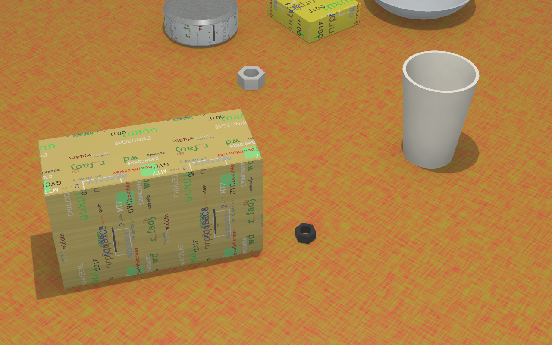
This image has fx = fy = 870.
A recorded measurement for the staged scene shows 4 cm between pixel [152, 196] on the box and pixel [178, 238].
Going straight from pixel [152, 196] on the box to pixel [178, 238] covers 4 cm.
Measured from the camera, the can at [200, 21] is 73 cm away.
